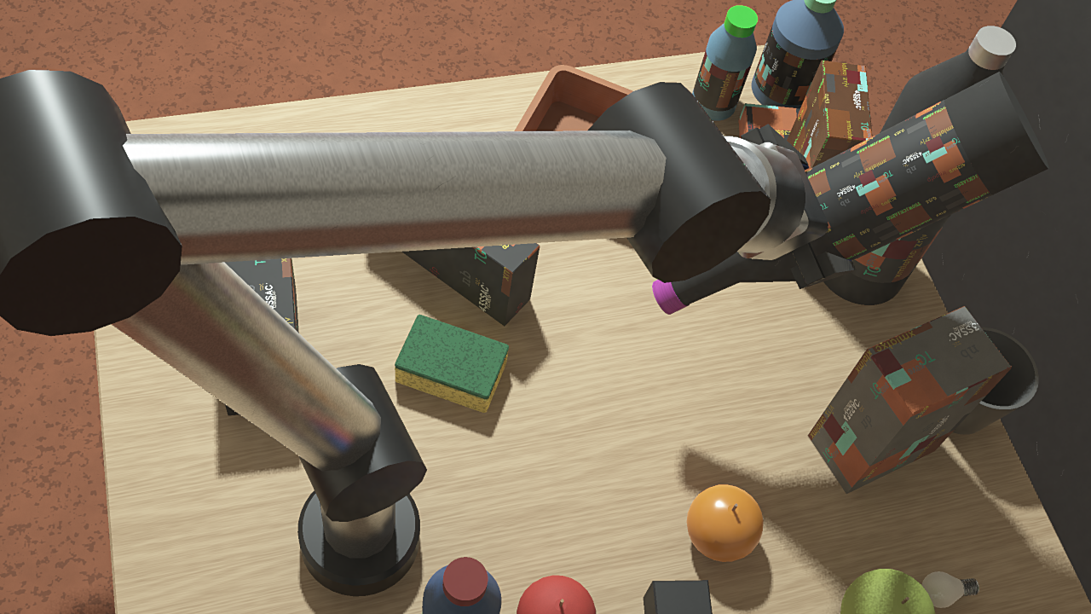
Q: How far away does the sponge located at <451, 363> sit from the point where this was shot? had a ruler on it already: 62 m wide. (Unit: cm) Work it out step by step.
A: 62 m can't be right, so I'll go by the picture.
Physical span ~ 6.2 cm
Edge pixels: (438, 397), (462, 329)
Span in pixels = sqrt((462 - 438)**2 + (397 - 329)**2) = 72 px
Focal length ~ 1190 px
Distance = focal length * physical span / span in pixels = 1190 * 6.2 / 72 = 102.5 cm
